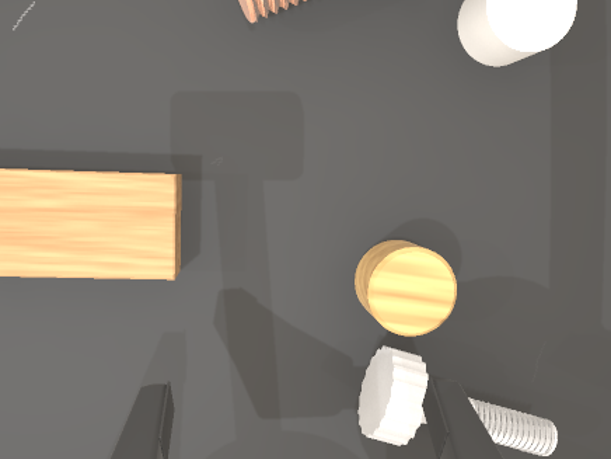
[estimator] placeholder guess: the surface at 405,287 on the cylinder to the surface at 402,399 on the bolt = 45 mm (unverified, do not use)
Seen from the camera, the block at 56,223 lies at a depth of 157 mm.
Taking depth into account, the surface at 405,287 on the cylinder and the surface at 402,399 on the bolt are 33 mm apart.
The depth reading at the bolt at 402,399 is 163 mm.
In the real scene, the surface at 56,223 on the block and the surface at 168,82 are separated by 56 mm, point to point.
